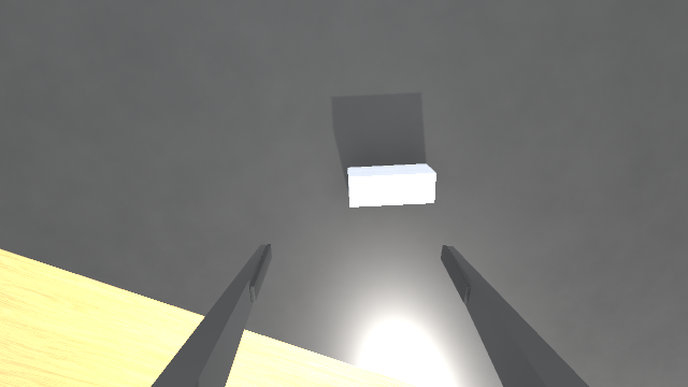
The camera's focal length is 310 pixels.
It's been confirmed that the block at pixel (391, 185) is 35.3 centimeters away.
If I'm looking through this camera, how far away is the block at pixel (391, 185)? 35.3 centimeters
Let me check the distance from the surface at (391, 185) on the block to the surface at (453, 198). 10.4 centimeters
